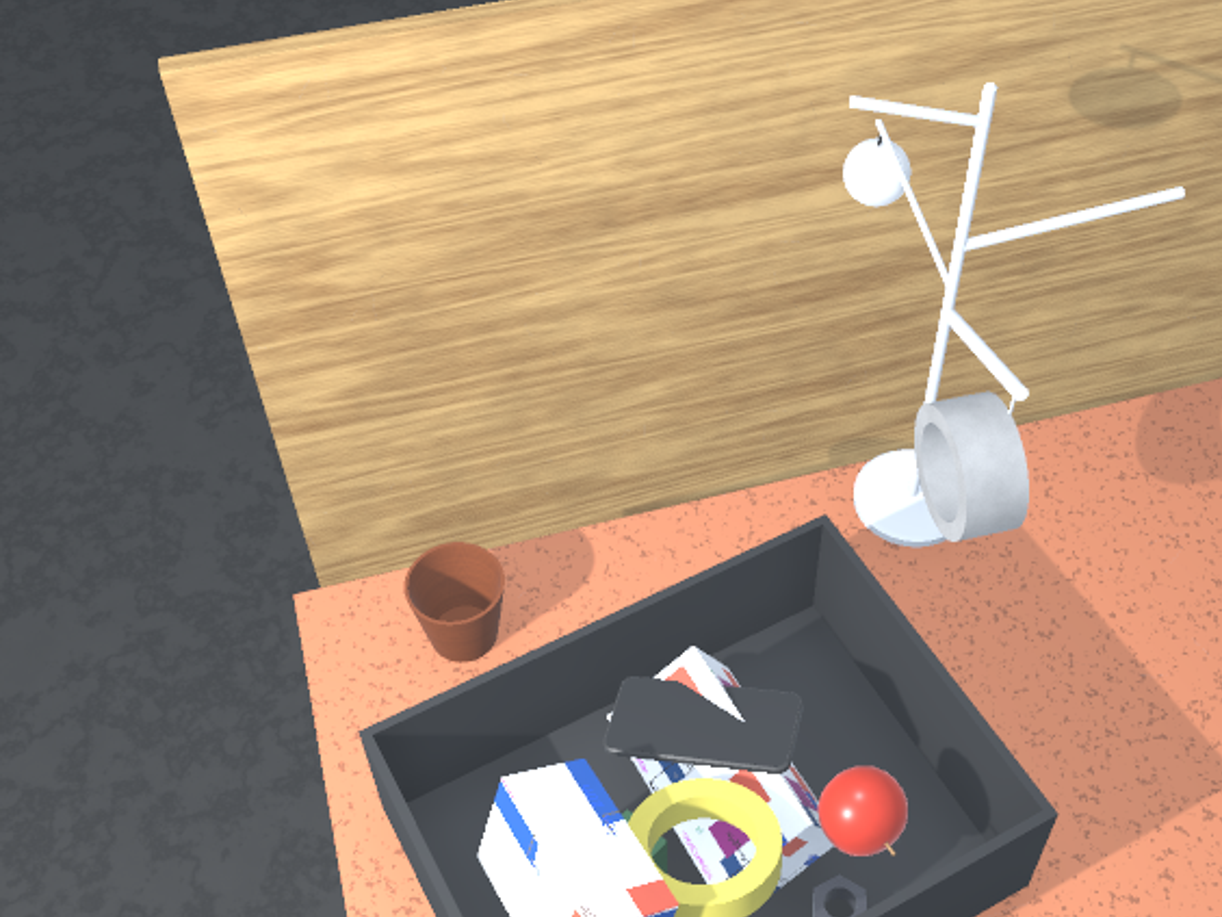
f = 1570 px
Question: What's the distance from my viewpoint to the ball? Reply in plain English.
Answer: Measured from the camera, the ball is 129.6 centimetres away.

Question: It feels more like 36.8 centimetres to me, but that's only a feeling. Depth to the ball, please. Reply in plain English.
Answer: Relative to the camera, the ball sits at a depth of 129.6 centimetres.

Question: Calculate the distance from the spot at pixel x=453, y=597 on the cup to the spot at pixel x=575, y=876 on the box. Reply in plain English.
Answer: In the real scene, the spot at pixel x=453, y=597 on the cup and the spot at pixel x=575, y=876 on the box are separated by 37.4 centimetres, point to point.

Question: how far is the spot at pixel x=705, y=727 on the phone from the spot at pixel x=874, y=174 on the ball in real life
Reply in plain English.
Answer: A string stretched from the spot at pixel x=874, y=174 on the ball to the spot at pixel x=705, y=727 on the phone would measure 47.7 centimetres.

